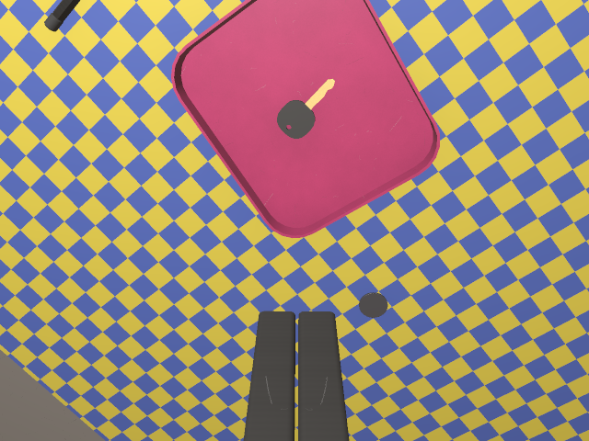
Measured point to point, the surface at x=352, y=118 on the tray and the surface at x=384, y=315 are 7.2 inches apart.
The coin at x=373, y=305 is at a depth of 16.8 inches.
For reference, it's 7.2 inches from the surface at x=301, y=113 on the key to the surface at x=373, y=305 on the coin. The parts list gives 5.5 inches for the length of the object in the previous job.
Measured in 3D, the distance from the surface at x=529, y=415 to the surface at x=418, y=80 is 13.4 inches.
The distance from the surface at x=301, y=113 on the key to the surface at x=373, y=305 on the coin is 7.2 inches.
